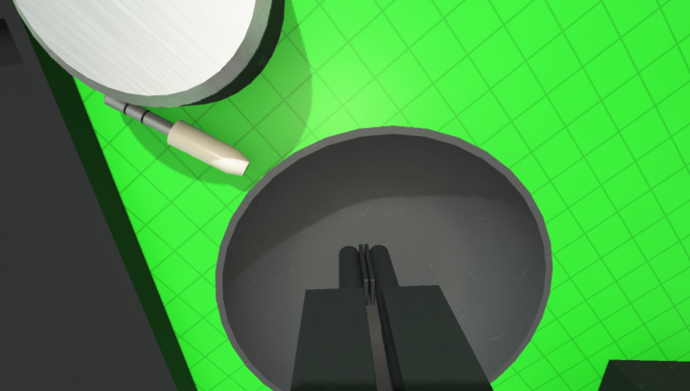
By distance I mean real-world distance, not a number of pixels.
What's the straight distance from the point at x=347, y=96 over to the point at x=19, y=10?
Just about 11.4 cm.

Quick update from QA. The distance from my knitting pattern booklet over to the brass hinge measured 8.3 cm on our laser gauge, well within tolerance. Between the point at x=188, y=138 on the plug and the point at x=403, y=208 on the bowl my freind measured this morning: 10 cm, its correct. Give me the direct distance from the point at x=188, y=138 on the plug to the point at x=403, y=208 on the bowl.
According to the information above, 10 cm.

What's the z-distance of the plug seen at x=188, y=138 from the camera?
13.7 cm.

